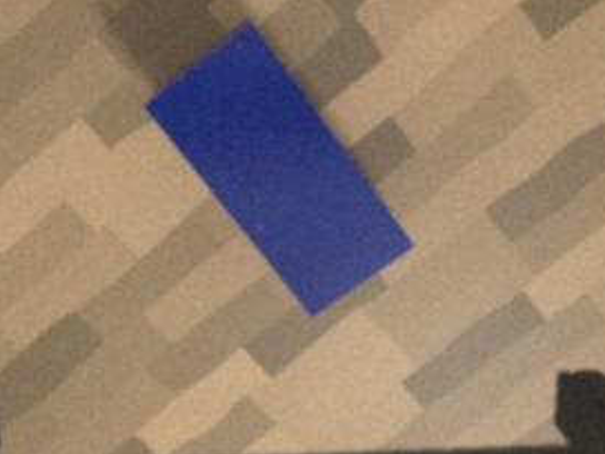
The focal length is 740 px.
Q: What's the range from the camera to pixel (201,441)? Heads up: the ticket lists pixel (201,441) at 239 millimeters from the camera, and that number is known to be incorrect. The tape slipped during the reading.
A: It's about 293 millimeters away.
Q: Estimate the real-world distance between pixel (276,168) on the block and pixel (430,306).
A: approx 94 millimeters
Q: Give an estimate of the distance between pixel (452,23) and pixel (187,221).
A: roughly 114 millimeters
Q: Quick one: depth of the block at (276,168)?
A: 225 millimeters or so.
